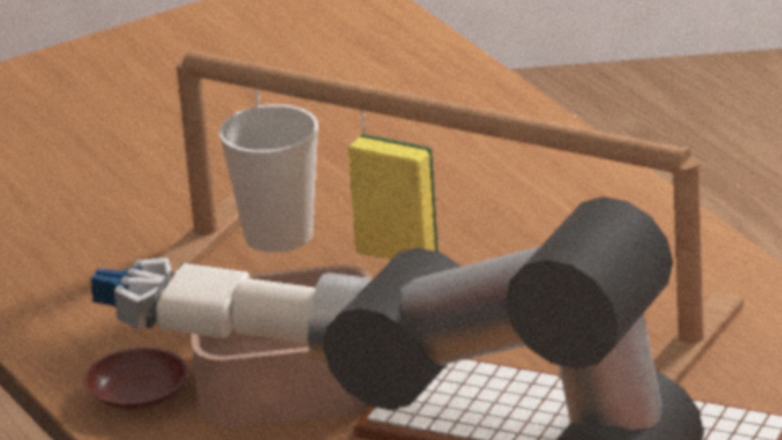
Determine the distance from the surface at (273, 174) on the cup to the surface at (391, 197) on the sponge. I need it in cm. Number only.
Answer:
11
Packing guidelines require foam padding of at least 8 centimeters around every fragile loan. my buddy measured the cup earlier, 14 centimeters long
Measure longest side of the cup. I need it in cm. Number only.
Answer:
14
